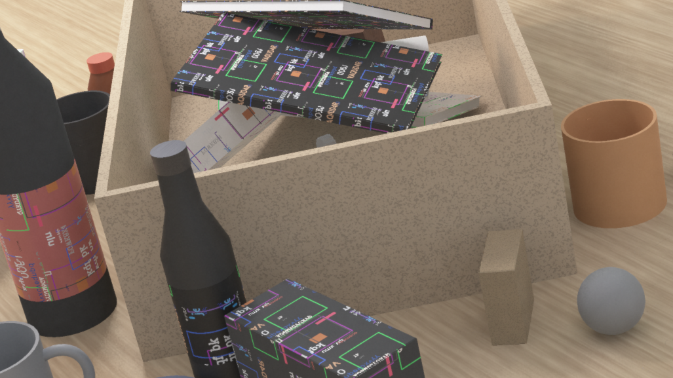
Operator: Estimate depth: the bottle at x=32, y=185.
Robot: 152 cm
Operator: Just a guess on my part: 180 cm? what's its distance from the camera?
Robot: 152 cm
